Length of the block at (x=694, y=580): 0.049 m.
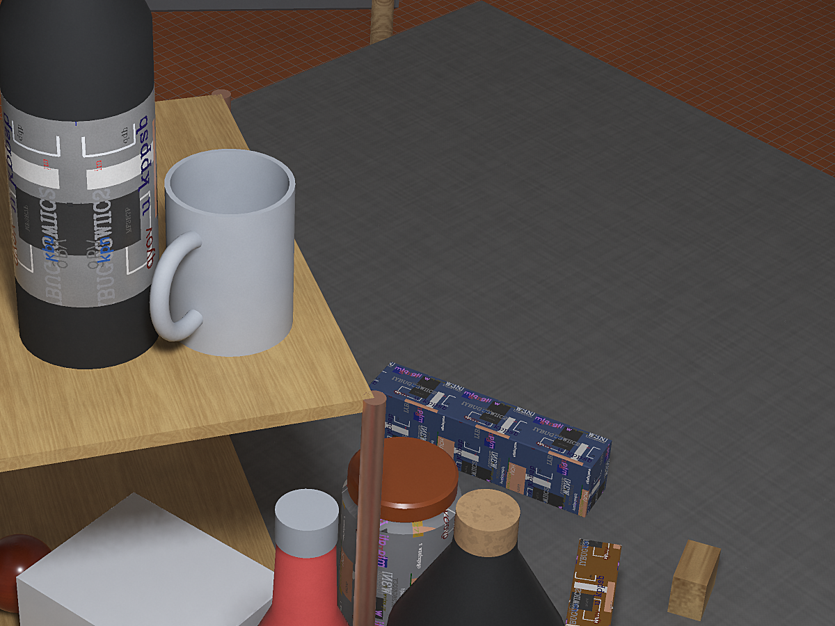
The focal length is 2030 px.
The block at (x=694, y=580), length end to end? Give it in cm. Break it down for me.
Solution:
Actual size = 4.9 cm, as given
No estimate is needed, so the answer is 4.9 cm.
